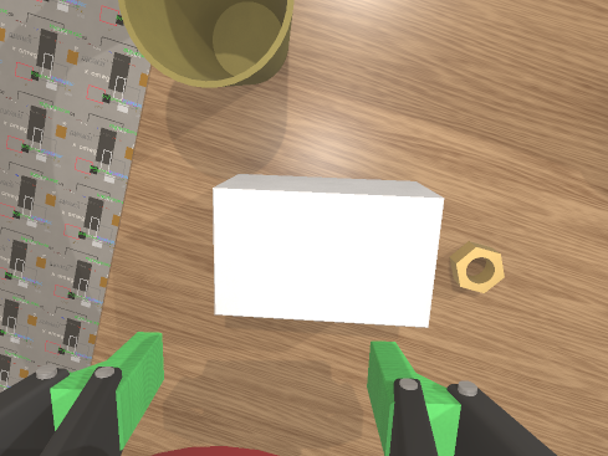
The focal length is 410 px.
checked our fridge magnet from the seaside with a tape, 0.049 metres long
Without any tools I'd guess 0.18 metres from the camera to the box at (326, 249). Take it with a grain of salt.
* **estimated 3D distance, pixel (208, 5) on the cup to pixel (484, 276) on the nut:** 0.27 metres.
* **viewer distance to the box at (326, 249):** 0.24 metres.
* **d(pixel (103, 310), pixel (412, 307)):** 0.26 metres.
